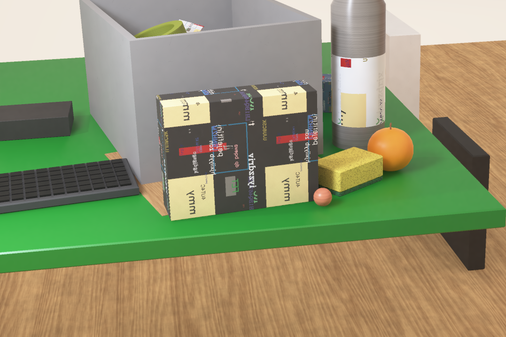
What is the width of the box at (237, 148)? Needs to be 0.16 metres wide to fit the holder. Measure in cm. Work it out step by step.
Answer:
Distance ≈ 122.9 cm
Opposite edges: (161, 158), (317, 142)
Apparent span = √((317 − 161)² + (158 − 142)²) = 157 px
Focal length ≈ 900 px
Physical span = distance × apparent span / focal length = 122.9 × 157 / 900 = 21.4 cm
